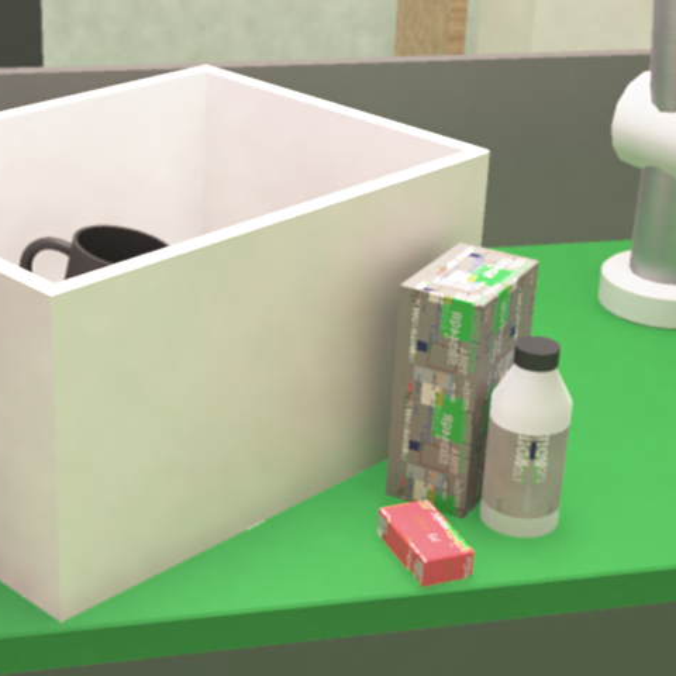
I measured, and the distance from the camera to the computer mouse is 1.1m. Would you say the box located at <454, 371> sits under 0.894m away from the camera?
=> No.
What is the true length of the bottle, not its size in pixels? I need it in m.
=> Approx. 0.138m.
